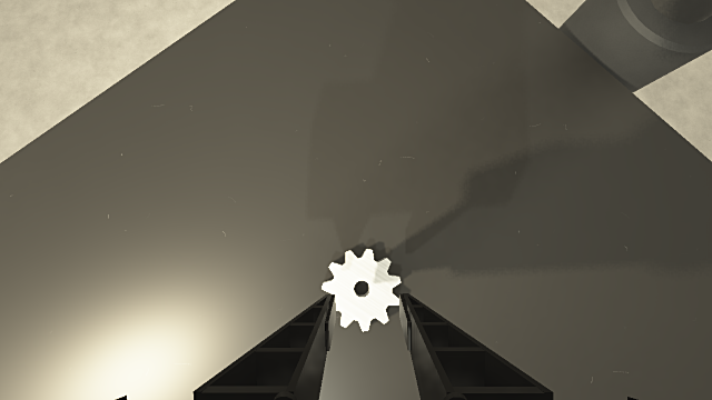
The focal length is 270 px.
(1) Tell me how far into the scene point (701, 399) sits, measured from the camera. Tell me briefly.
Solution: It's about 16.4 centimetres away.
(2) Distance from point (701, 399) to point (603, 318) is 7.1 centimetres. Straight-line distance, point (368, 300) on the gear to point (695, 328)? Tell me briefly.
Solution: It comes to 20.9 centimetres.
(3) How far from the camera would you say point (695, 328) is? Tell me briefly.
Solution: It's 17.3 centimetres away.
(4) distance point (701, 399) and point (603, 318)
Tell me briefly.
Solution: 7.1 centimetres, as you mentioned.
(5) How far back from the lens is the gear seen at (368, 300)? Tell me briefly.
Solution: The camera is 15.9 centimetres from the gear seen at (368, 300).
